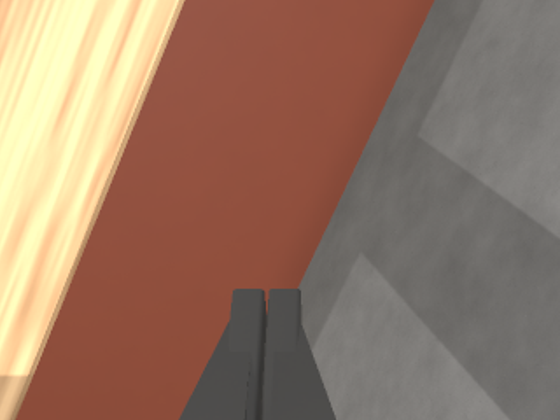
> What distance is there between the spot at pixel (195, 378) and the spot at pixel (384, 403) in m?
0.364 m
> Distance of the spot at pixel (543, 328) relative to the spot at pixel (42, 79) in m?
0.388 m
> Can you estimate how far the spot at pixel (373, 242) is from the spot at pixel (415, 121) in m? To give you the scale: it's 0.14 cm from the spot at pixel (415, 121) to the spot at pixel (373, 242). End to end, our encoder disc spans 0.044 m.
I think there's been a mix-up: it looks like 0.138 m, not 0.14 cm.
